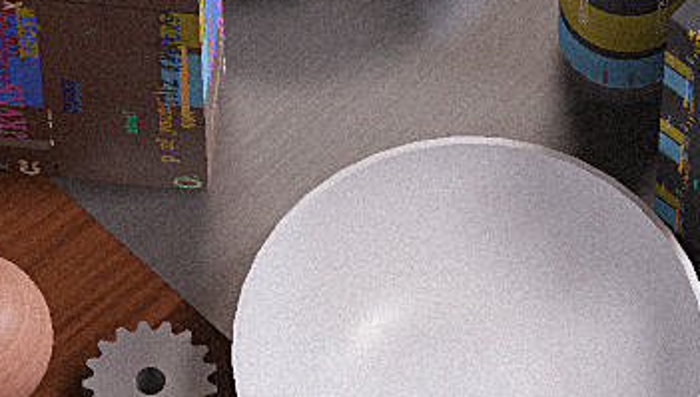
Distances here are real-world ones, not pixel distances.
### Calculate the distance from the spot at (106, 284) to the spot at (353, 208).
0.1 meters

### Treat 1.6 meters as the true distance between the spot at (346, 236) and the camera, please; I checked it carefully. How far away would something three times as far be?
4.8 meters

